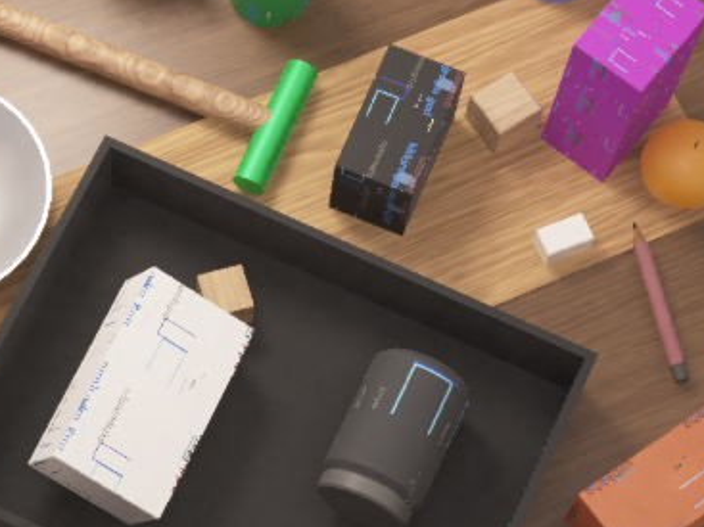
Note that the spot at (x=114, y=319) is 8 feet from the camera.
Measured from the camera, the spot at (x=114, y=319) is 8 feet away.
